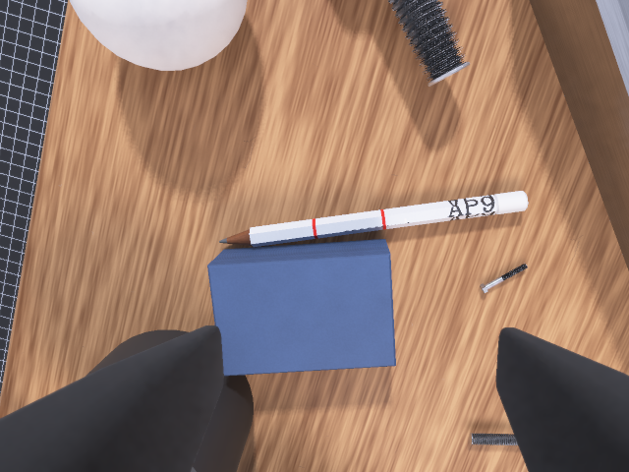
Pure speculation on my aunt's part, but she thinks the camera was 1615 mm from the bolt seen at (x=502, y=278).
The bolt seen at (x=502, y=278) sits 241 mm from the camera.
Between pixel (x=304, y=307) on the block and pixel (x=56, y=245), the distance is 131 mm.
